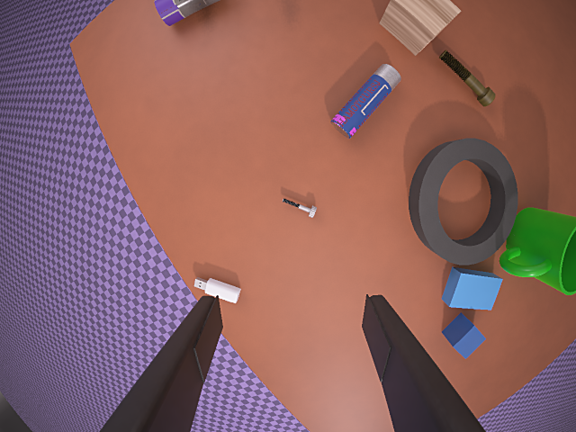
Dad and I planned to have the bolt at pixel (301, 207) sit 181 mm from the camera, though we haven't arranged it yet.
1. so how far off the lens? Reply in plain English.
The camera is separated from the bolt at pixel (301, 207) by 227 mm.
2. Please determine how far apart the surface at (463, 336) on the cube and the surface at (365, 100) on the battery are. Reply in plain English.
The straight-line distance between the surface at (463, 336) on the cube and the surface at (365, 100) on the battery is 235 mm.
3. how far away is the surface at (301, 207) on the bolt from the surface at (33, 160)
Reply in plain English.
Taking depth into account, the surface at (301, 207) on the bolt and the surface at (33, 160) are 1602 mm apart.
